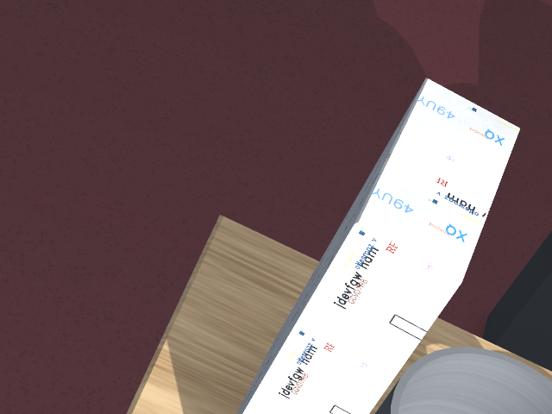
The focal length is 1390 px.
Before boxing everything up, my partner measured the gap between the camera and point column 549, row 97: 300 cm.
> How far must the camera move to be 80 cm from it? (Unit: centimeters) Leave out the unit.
220
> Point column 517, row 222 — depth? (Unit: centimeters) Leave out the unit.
269.3
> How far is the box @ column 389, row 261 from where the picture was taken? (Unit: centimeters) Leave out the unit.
55.1
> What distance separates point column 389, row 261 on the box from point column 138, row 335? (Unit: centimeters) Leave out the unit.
167.8
